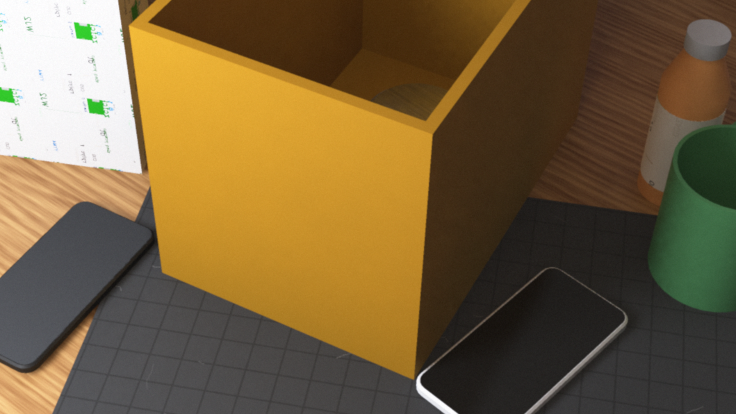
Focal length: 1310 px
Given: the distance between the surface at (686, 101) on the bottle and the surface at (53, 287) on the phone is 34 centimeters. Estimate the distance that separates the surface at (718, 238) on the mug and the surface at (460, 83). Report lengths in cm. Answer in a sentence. I get 17.4cm.
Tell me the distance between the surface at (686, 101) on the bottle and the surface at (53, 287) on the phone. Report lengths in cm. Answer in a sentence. I get 34cm.
